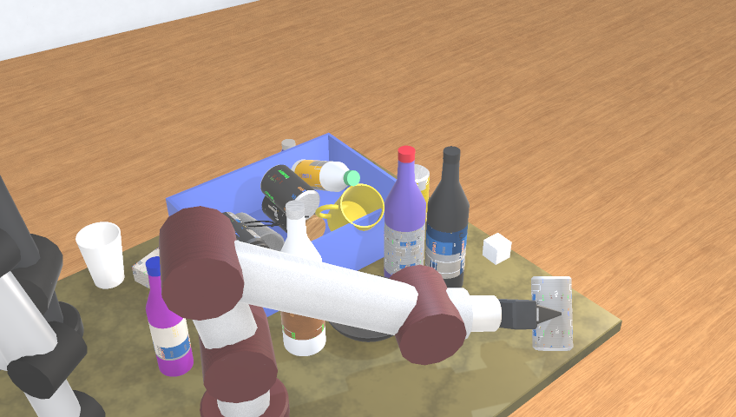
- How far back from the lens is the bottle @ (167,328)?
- 1.34 meters
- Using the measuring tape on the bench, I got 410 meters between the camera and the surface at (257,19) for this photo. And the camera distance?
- It looks closer to 4.46 meters, so I'd double-check that 410 meters.
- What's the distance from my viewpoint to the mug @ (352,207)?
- 1.68 meters
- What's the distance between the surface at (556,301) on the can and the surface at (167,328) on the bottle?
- 0.64 meters
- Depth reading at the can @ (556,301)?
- 1.34 meters
